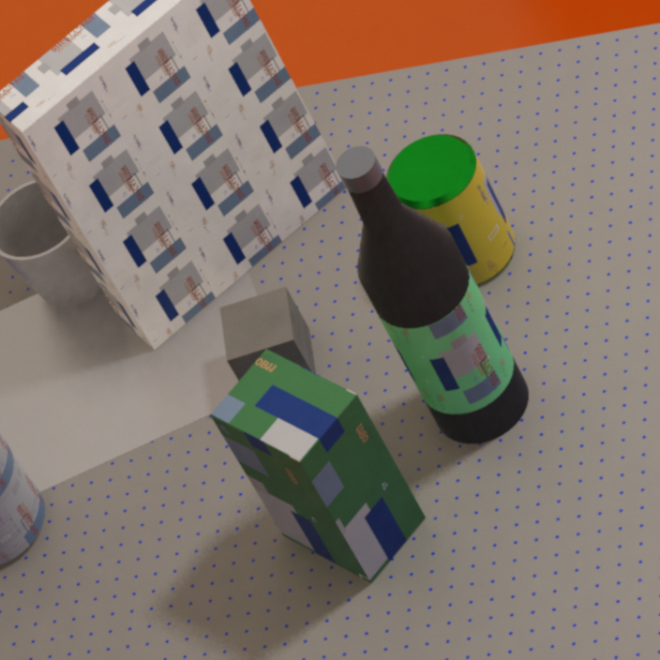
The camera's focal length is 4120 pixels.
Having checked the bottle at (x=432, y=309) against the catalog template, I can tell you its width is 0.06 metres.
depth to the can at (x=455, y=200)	2.55 metres
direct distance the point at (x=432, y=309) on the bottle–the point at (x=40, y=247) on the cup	0.39 metres
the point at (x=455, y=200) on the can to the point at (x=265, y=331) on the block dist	0.15 metres
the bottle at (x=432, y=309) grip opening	0.06 metres
